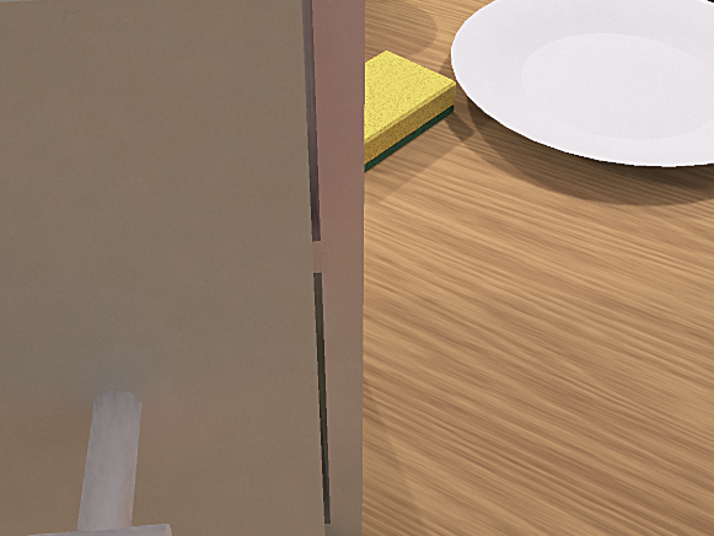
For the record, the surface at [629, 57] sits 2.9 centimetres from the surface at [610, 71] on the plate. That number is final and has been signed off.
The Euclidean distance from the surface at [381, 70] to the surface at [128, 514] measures 56.6 centimetres.
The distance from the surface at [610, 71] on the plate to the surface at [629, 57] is 2.9 centimetres.
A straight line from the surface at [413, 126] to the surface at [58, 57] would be 54.5 centimetres long.
